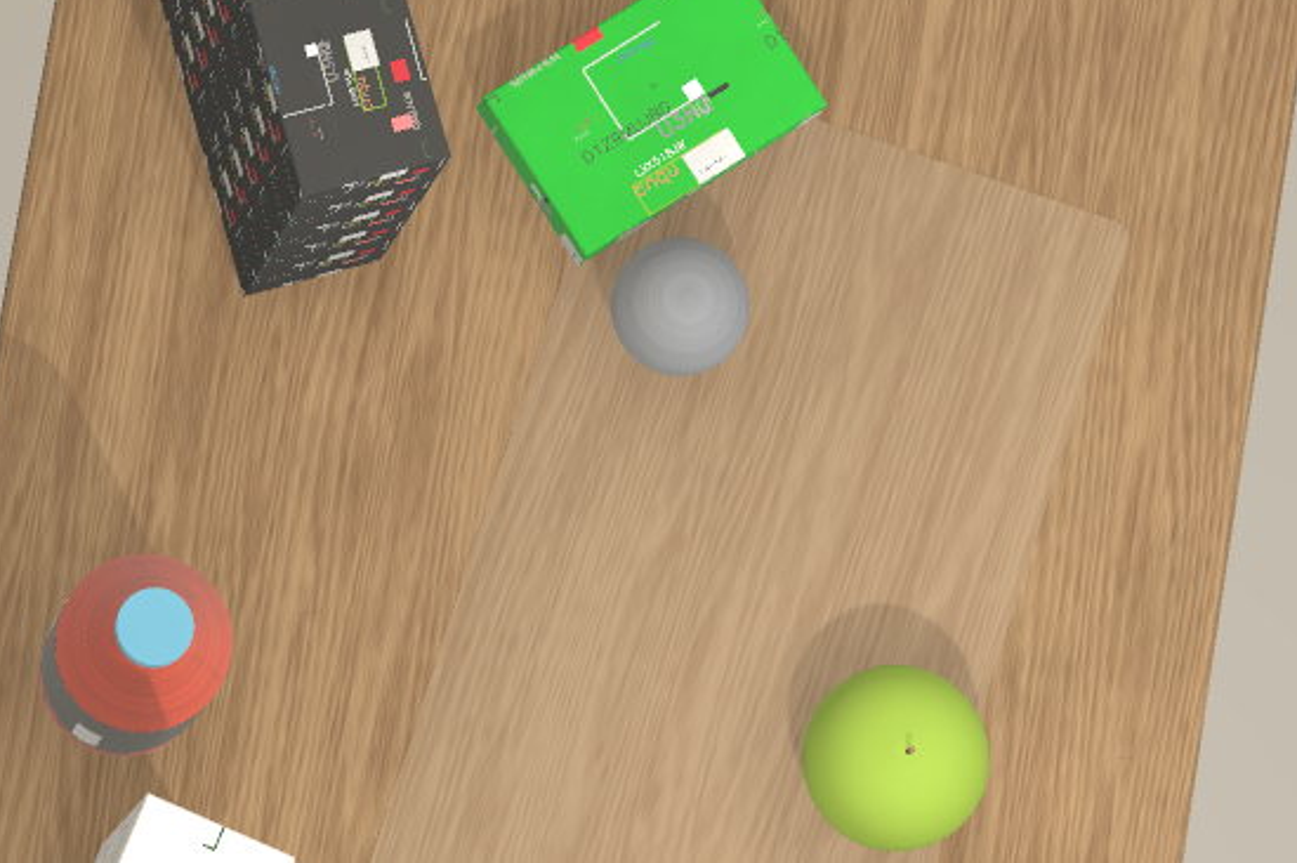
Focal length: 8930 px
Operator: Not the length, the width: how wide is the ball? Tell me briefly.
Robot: Just about 0.2 feet.
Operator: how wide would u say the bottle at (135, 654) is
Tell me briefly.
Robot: Just about 0.2 feet.
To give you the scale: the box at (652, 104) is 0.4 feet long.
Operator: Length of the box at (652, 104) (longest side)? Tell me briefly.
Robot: Using the given value, 0.4 feet.
